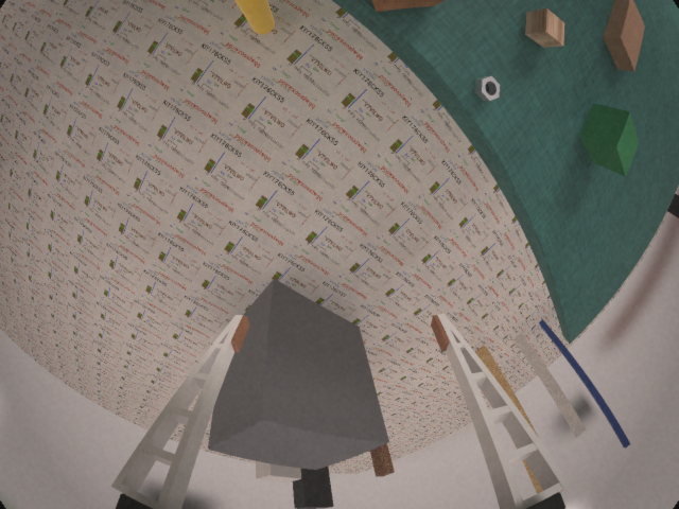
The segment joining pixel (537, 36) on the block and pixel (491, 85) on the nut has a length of 2.8 in.
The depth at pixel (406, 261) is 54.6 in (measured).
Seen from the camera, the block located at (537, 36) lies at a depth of 4.1 in.
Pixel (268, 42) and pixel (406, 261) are 49.2 in apart.
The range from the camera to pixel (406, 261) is 54.6 in.
